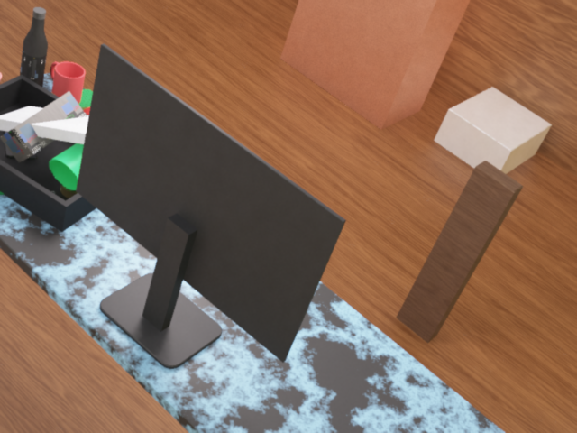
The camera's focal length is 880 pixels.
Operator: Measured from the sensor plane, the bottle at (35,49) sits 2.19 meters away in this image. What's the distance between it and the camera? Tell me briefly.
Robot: It's 2.19 meters, as stated.
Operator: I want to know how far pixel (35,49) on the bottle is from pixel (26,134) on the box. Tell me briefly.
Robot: 0.34 meters
